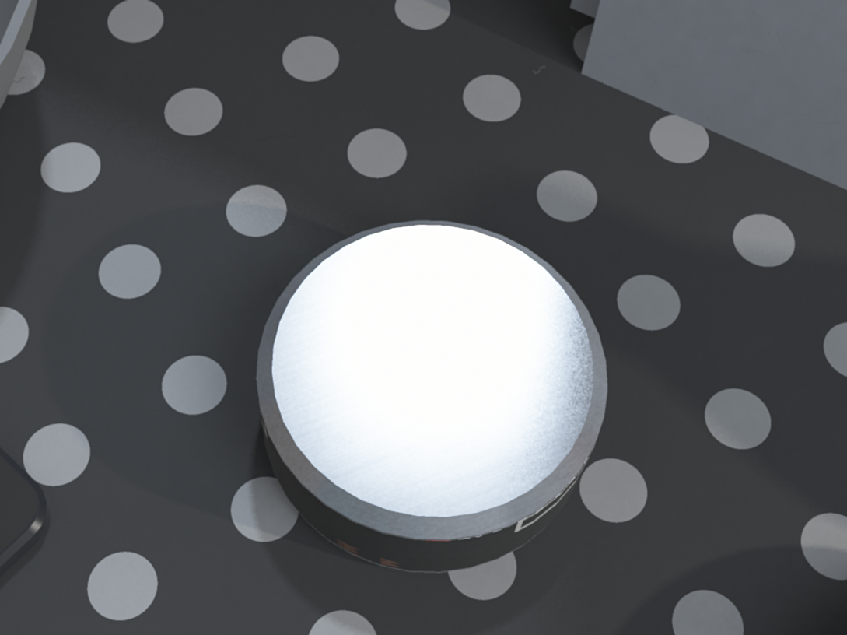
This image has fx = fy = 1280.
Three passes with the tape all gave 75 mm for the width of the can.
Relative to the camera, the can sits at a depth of 272 mm.
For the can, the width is 75 mm.
